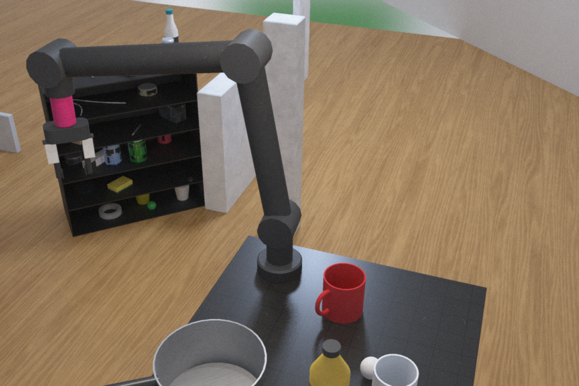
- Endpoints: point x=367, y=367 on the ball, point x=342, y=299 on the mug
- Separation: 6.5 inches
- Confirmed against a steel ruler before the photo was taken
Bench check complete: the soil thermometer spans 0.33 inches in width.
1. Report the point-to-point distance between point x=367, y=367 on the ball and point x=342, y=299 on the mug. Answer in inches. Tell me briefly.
6.5 inches, going by the figure you gave.
